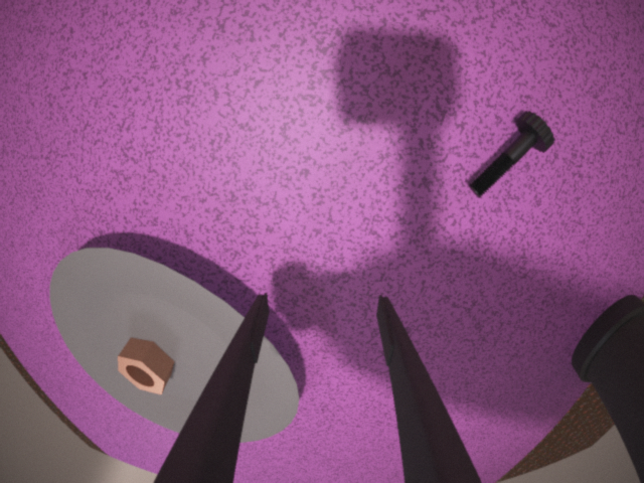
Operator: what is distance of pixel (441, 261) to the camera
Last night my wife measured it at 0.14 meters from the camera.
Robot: 0.14 meters.
